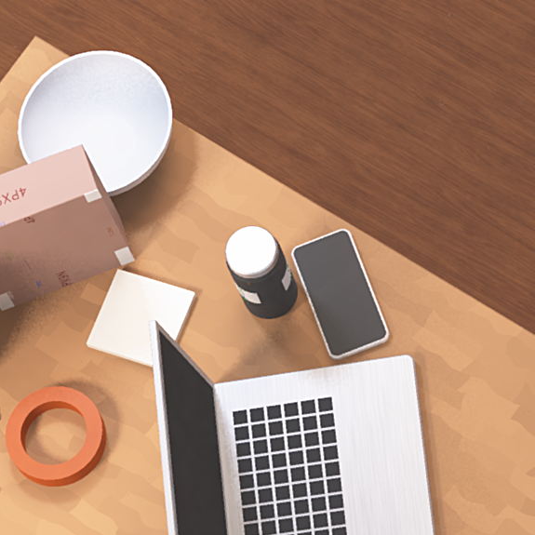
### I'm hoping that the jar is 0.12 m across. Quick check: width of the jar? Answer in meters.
Around 0.06 m

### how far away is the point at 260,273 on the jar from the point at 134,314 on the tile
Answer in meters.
Around 0.2 m

